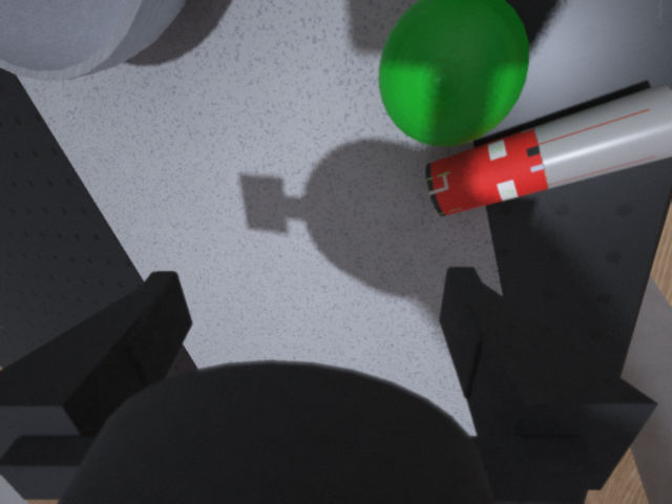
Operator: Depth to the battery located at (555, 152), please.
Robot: approximately 11.2 cm
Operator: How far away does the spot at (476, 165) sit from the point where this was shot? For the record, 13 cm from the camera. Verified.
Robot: 13 cm
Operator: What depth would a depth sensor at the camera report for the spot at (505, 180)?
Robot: approximately 12.7 cm
